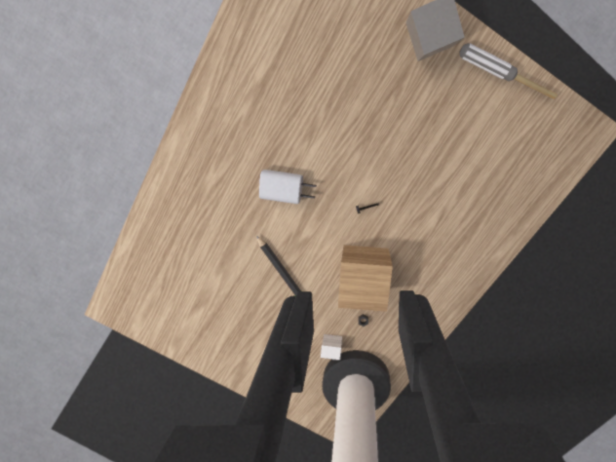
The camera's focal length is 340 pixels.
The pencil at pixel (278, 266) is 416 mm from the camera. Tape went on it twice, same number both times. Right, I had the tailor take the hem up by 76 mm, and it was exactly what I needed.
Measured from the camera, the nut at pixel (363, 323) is 430 mm away.
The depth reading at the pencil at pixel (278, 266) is 416 mm.
